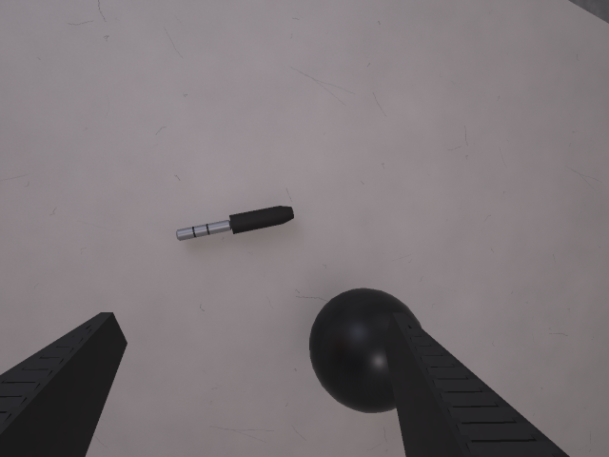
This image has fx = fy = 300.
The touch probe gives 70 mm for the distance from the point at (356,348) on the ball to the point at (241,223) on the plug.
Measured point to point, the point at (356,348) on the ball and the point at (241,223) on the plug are 70 mm apart.
